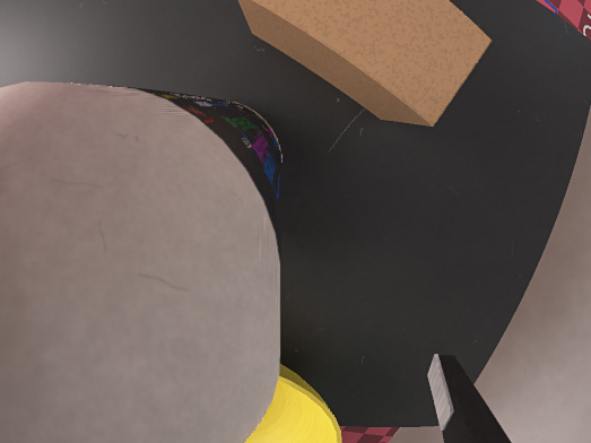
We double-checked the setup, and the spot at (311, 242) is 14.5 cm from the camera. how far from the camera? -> 14.5 cm
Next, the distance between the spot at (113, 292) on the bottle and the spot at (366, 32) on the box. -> 7.9 cm
